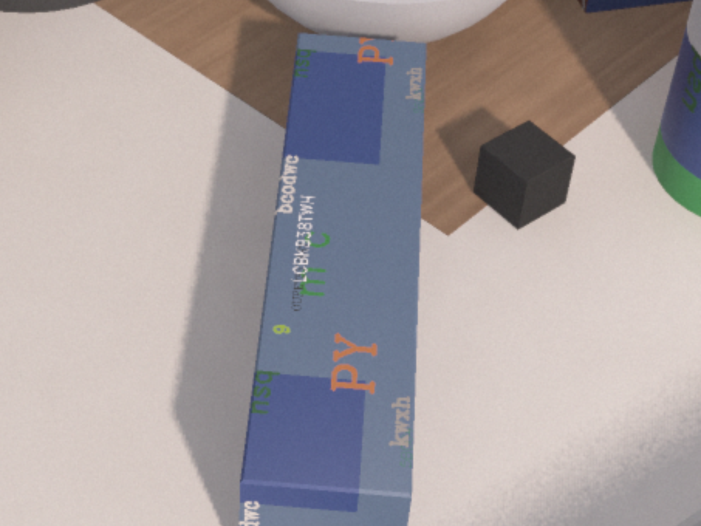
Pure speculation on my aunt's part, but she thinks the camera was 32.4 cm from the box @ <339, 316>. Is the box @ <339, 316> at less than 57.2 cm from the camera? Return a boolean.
true
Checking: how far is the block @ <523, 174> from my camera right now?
The scene depth at the block @ <523, 174> is 48.1 cm.
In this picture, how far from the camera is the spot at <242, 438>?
The spot at <242, 438> has a depth from the camera of 43 cm.
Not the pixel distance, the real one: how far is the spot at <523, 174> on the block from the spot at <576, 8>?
The direct distance between the spot at <523, 174> on the block and the spot at <576, 8> works out to 12.5 cm.
